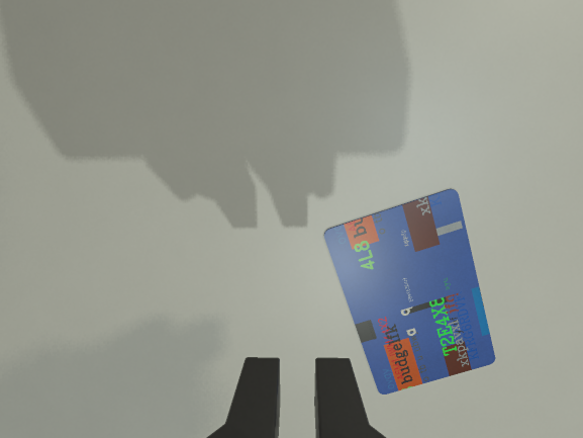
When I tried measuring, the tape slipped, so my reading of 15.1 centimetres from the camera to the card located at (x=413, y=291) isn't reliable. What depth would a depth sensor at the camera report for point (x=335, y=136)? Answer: Around 16.1 centimetres.
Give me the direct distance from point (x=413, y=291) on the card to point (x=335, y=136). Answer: Around 7.3 centimetres.
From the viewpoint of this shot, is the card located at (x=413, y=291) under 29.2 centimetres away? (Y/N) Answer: Y.
